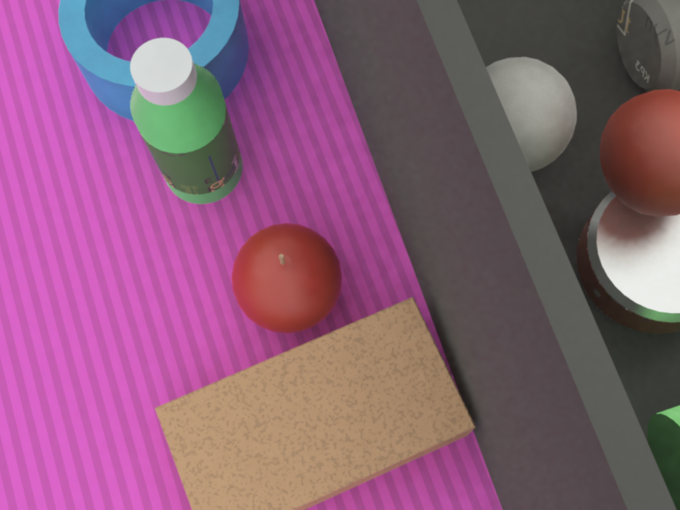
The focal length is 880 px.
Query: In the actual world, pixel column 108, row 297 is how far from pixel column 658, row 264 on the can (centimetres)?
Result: 31.2 centimeters.
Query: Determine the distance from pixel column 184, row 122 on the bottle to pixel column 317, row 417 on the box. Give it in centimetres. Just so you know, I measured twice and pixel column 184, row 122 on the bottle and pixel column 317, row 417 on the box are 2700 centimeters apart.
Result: I think there's been a mix-up: it looks like 16.5 centimeters, not 2700 centimeters.
